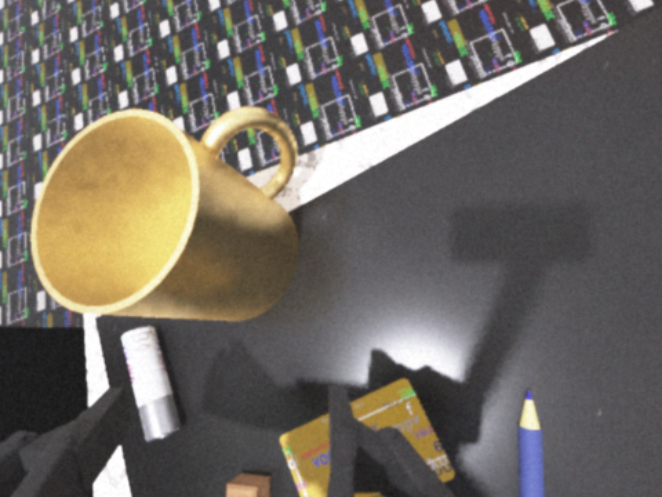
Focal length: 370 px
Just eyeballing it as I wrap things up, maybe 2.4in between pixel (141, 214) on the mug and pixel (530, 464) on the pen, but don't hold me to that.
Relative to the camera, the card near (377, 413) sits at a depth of 8.2in.
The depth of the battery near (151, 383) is 9.3in.
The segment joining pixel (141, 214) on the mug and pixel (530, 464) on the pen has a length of 9.8in.
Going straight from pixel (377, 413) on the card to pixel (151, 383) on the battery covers 5.7in.
